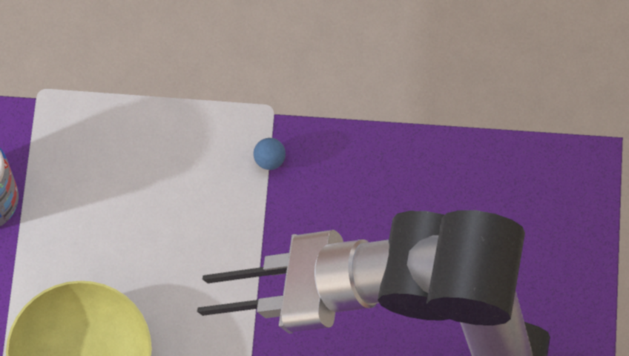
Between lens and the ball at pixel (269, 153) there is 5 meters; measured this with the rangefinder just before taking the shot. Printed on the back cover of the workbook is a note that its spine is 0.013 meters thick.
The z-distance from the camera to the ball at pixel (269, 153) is 5 meters.
